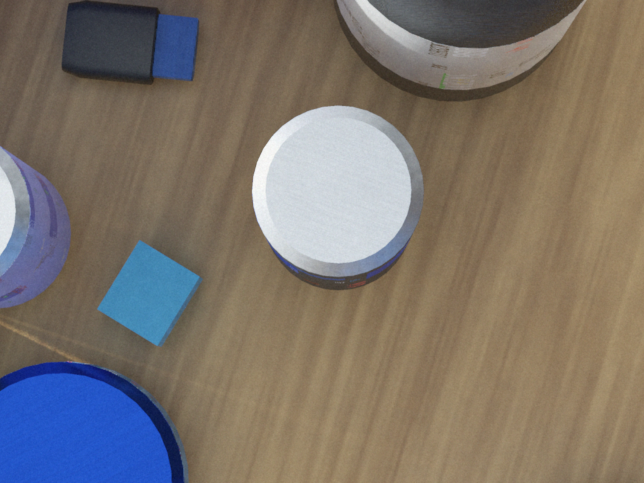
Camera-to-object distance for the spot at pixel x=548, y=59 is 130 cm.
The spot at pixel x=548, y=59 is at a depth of 130 cm.
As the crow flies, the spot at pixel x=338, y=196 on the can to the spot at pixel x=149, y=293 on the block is 17.9 cm.
